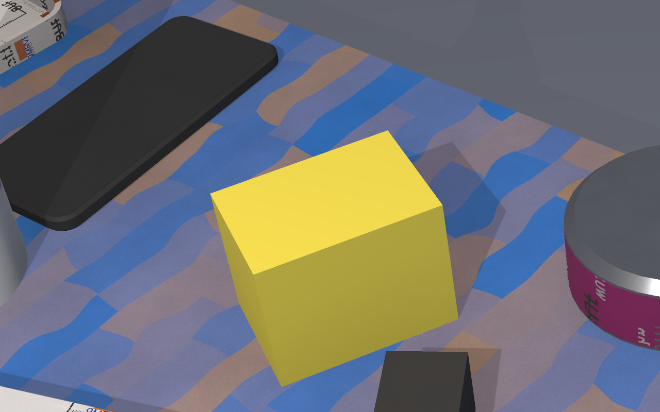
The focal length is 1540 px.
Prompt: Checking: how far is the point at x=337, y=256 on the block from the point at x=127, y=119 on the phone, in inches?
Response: About 7.7 inches

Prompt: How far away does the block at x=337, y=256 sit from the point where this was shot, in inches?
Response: About 21.4 inches

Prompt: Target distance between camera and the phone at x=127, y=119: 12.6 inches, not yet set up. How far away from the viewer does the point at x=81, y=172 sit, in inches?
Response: About 26.7 inches

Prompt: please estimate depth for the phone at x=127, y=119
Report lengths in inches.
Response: About 27.7 inches

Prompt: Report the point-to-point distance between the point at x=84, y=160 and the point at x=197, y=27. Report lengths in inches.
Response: About 4.2 inches

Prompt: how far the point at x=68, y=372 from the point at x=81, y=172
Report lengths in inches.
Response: About 4.6 inches

